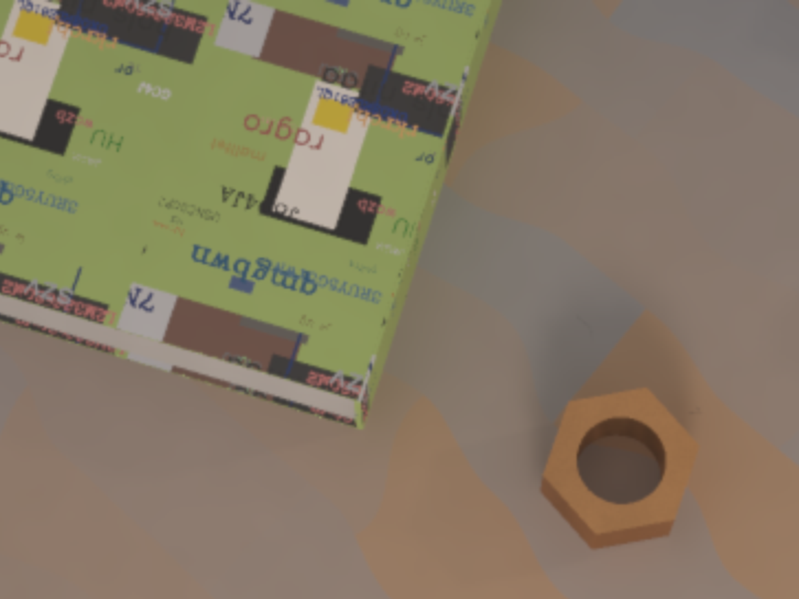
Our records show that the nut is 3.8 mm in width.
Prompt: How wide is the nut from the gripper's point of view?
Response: It looks closer to 3.8 cm, so I'd double-check that 3.8 mm.

